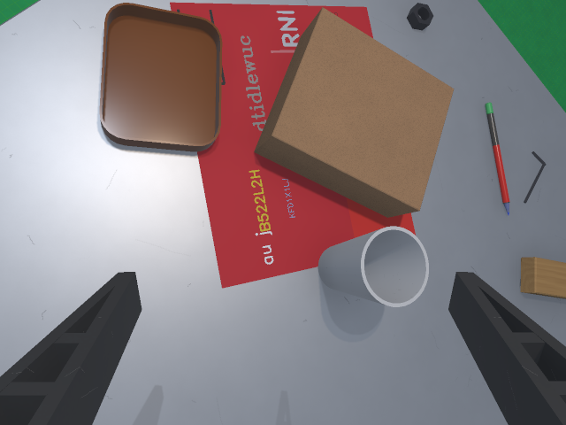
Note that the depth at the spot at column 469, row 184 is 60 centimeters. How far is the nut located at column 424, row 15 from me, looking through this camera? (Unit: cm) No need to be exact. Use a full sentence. The nut located at column 424, row 15 is at a depth of 60 centimeters.
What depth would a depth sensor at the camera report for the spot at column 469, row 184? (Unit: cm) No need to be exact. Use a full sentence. Along the camera's viewing axis, the spot at column 469, row 184 is 60 centimeters out.
